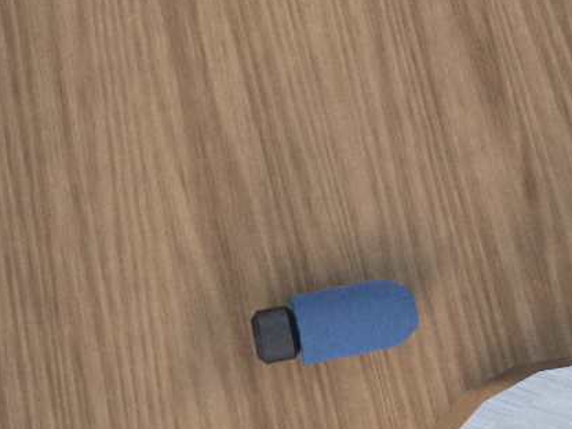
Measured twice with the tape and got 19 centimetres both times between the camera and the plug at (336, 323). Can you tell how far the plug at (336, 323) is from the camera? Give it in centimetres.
19 centimetres

